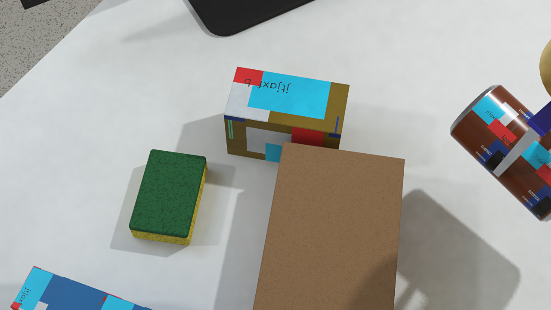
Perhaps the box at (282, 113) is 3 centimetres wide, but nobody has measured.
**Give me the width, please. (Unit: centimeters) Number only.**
12.1

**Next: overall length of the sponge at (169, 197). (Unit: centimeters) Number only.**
9.8

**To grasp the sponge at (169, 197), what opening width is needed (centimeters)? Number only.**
6.5

